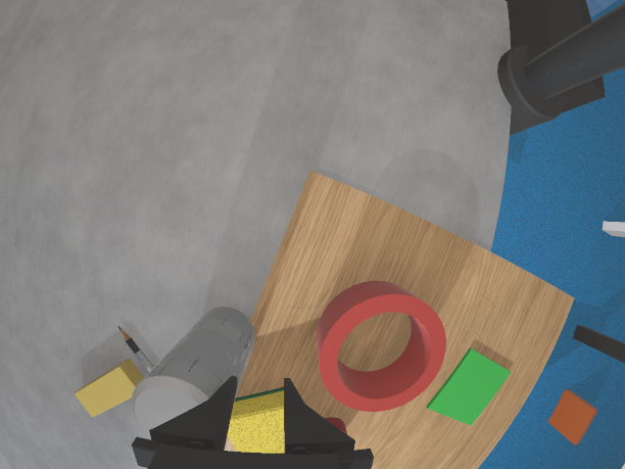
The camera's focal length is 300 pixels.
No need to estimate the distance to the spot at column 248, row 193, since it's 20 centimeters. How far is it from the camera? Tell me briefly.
The distance between the lens and the spot at column 248, row 193 is 20 centimeters.

